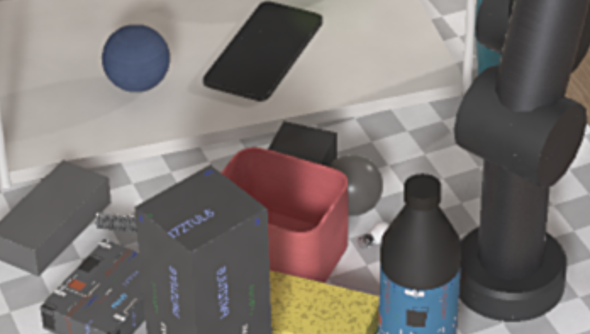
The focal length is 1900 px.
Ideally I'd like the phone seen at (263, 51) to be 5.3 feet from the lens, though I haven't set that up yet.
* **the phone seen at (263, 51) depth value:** 6.2 feet
